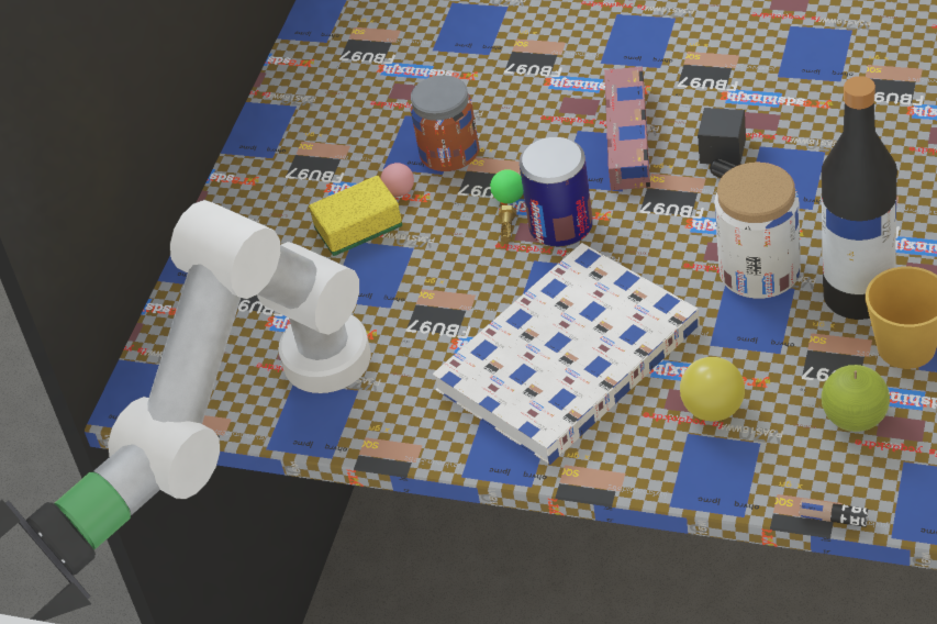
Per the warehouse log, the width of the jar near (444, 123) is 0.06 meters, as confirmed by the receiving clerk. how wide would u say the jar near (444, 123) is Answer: 0.06 meters.
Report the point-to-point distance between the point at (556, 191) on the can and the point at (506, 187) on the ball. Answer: 0.1 meters.
